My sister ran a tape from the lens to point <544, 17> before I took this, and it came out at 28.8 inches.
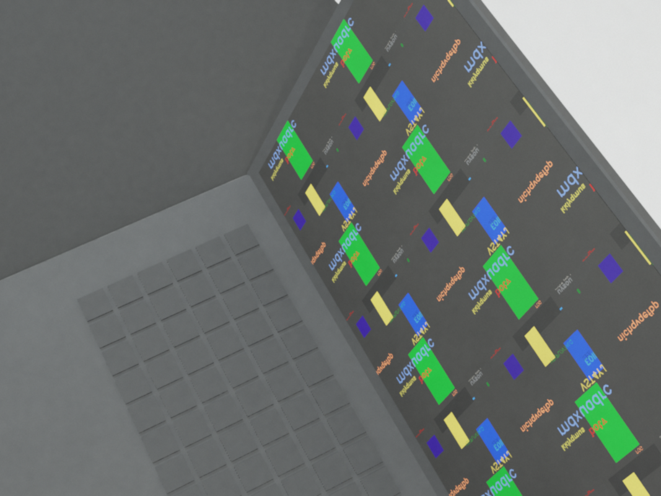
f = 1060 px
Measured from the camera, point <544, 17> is 28.8 inches away.
